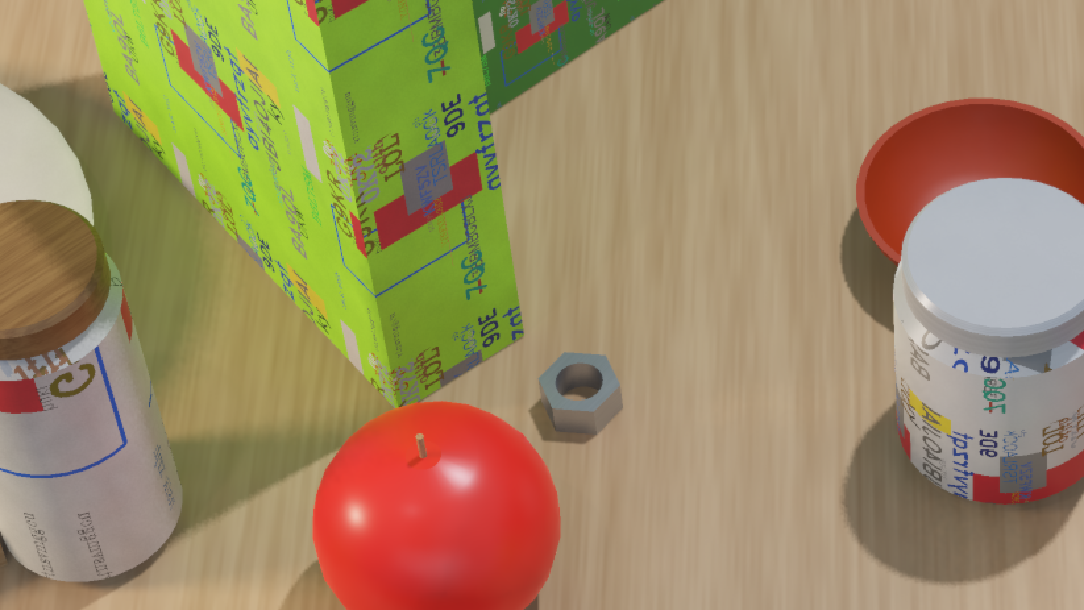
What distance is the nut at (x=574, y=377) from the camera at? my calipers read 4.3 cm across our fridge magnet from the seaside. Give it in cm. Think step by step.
Actual size ~ 2.8 cm
Edge pixels: (540, 393), (621, 393)
Apparent size = 621 - 540 = 81 px
Focal length ~ 3490 px
Depth = focal length * actual size / apparent size = 3490 * 2.8 / 81 = 120.6 cm
